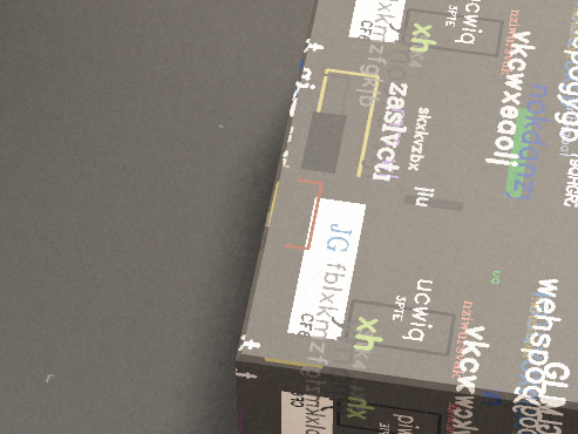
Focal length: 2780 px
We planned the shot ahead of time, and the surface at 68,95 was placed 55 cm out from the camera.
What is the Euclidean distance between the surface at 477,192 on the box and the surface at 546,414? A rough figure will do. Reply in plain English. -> The vector from the surface at 477,192 on the box to the surface at 546,414 has a length of 4 cm.
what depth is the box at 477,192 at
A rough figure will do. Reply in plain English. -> The box at 477,192 sits 45 cm from the camera.
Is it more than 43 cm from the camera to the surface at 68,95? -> yep
